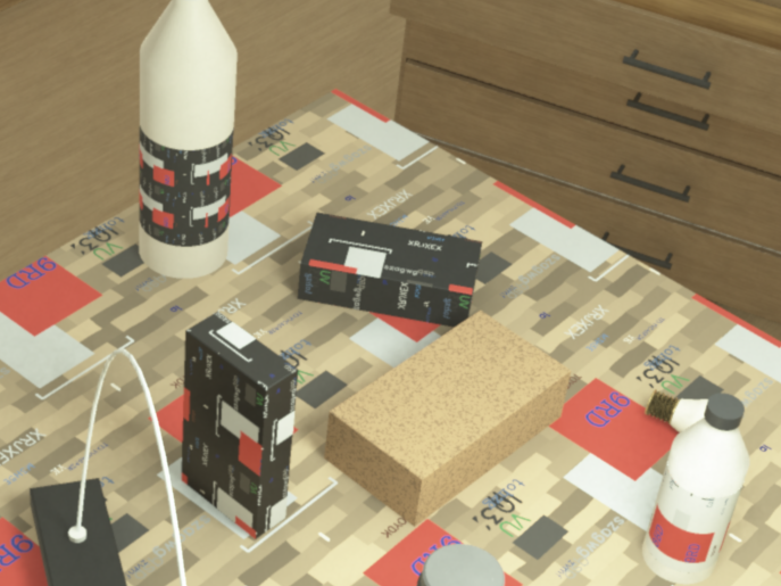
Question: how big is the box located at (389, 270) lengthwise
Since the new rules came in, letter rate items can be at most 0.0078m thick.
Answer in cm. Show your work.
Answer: Depth: about 170.3 cm
Edge pixels: (304, 254), (474, 285)
Apparent size = sqrt((474 - 304)^2 + (285 - 254)^2) = 173 px
Focal length: about 1770 px
Real size = depth * apparent size / focal length = 170.3 * 173 / 1770 = 16.6 cm
